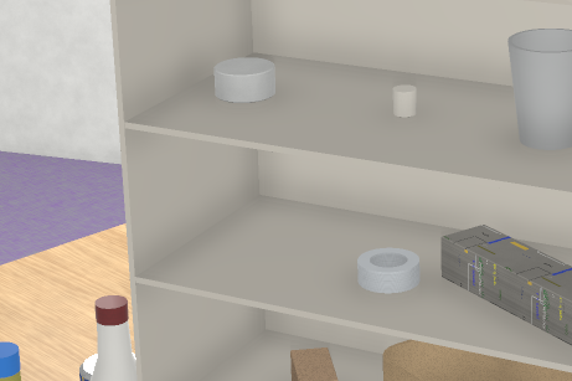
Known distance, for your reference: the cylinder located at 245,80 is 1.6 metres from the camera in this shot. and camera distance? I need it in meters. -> 1.6 metres
